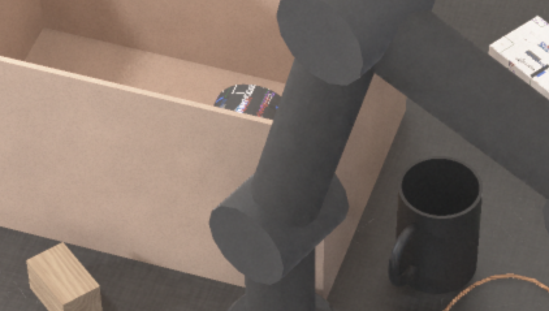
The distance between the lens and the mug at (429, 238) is 6.7 feet.
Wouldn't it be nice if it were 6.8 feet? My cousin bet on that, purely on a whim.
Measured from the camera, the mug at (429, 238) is 6.7 feet away.
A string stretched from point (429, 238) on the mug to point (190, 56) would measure 1.2 feet.
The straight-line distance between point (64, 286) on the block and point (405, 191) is 1 foot.
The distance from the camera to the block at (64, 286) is 6.8 feet.
